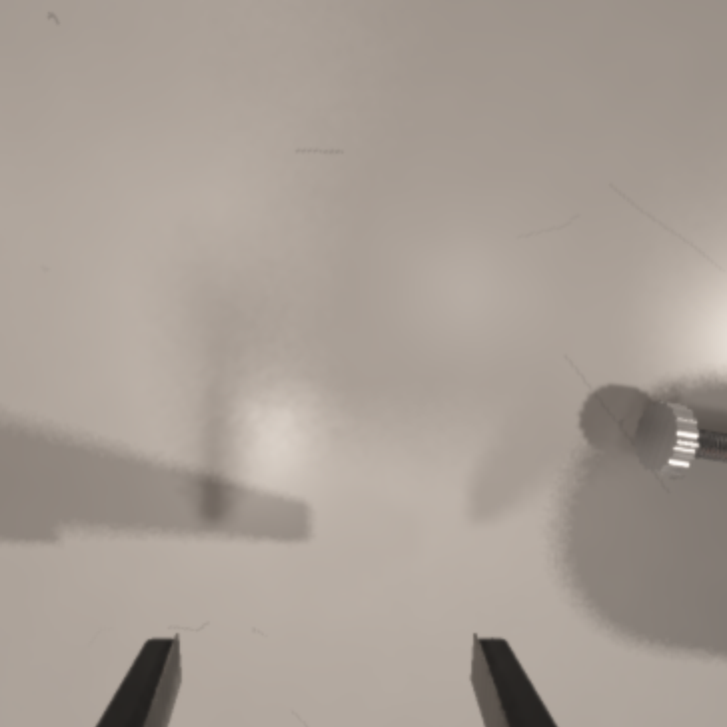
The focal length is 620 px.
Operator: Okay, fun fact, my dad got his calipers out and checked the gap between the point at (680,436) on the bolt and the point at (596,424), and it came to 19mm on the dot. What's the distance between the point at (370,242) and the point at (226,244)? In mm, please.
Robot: 32
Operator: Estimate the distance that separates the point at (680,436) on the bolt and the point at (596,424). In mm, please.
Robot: 19
